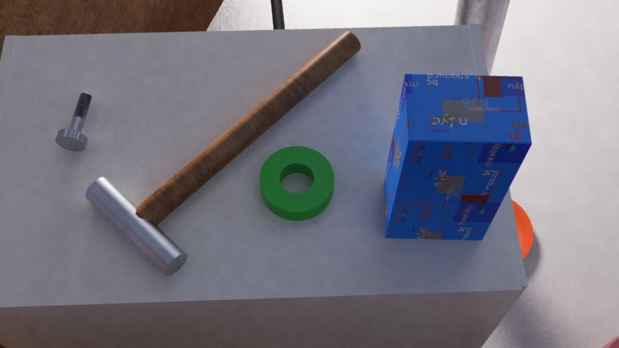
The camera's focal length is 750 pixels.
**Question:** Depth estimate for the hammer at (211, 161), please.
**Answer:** 701 mm.

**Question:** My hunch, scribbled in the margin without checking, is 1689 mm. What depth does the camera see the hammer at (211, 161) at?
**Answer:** 701 mm.

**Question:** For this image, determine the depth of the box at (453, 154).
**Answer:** 555 mm.

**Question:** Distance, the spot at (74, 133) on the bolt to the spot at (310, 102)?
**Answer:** 232 mm.

